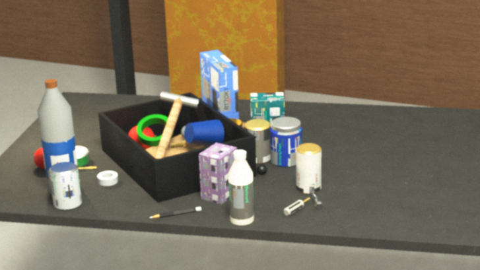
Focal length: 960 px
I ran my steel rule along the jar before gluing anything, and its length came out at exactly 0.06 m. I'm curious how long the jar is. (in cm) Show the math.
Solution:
Physical size ≈ 6.0 cm (from the question)
There's nothing to calculate: the length is 6.0 cm.
